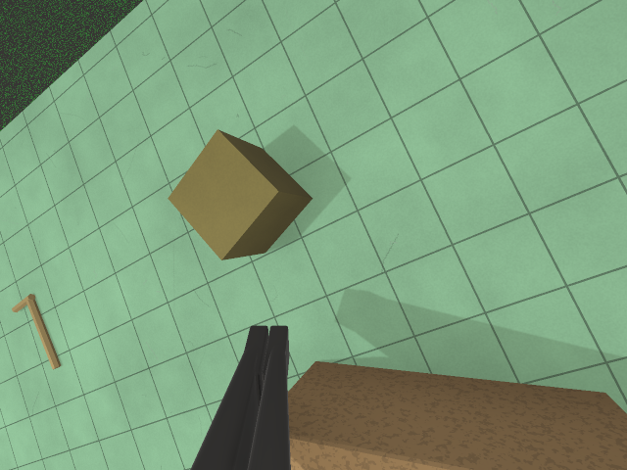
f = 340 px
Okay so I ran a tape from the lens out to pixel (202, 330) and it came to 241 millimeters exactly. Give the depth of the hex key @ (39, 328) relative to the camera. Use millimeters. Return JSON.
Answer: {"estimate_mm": 293}
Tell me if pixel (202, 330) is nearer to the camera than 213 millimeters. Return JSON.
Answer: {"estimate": false}
